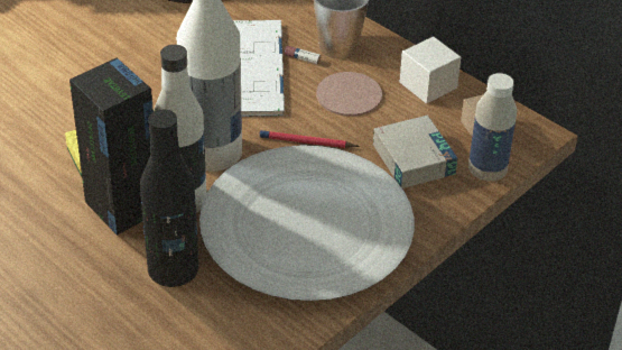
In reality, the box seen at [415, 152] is 0.08 m wide.
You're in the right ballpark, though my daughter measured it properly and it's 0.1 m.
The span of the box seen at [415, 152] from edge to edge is 0.1 m.
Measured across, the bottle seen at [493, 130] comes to 0.06 m.
